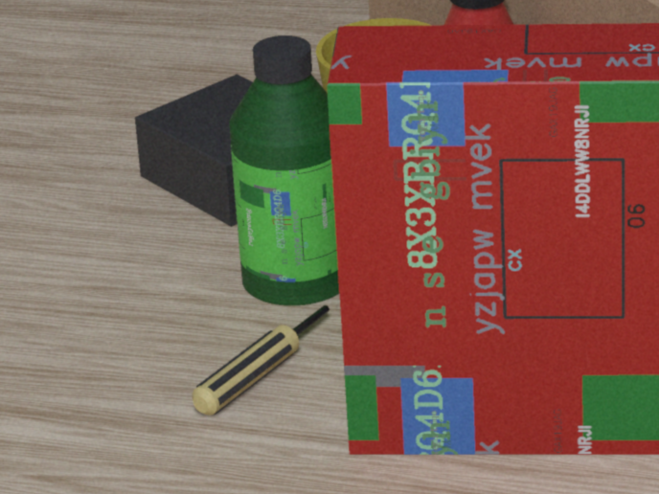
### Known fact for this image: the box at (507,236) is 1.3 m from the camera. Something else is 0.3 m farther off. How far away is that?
That comes to 1.6 m.

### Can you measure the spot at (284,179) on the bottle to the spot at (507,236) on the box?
0.2 m

